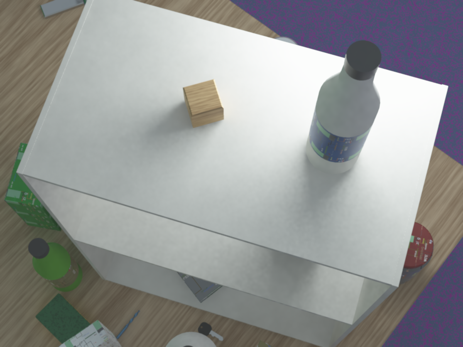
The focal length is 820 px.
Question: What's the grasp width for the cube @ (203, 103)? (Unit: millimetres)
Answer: That'd be about 38 millimeters.

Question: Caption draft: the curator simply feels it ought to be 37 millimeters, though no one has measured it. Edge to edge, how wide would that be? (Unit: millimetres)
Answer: That'd be about 38 millimeters.

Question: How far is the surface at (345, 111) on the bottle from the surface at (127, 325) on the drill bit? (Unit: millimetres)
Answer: Approximately 841 millimeters.

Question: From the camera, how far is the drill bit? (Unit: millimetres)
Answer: It's about 1473 millimeters away.

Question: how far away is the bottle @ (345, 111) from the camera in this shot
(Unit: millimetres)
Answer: Roughly 757 millimeters from the viewpoint.

